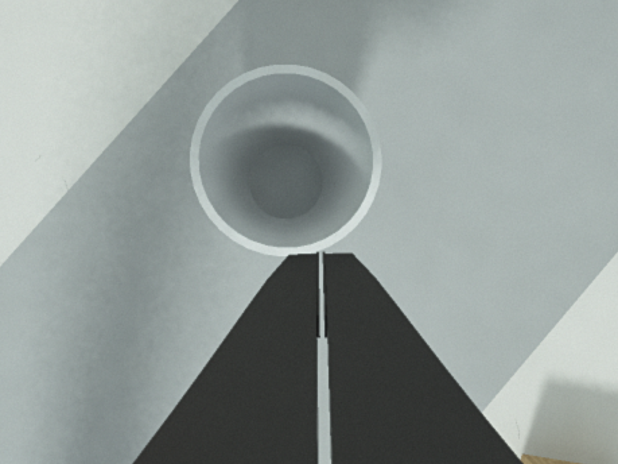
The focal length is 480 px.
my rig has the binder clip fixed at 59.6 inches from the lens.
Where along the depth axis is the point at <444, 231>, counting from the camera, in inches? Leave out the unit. 10.6
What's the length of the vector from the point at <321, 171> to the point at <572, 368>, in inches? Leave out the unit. 7.3
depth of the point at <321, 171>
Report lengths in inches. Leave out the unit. 10.3
